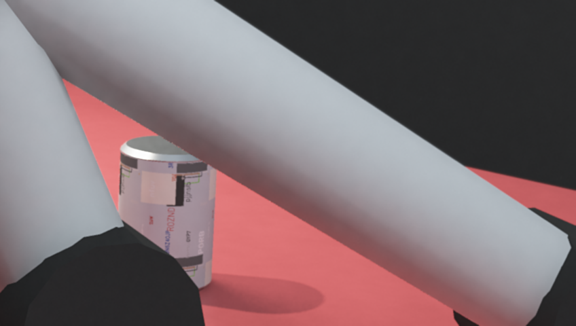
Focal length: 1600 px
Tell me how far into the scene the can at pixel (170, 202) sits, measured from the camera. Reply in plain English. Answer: Approximately 1187 millimeters.
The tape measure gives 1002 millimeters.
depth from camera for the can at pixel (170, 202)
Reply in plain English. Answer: That's given as 1002 millimeters.
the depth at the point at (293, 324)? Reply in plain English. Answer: The camera is 982 millimeters from the point at (293, 324).
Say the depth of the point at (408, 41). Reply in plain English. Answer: It's 3650 millimeters away.
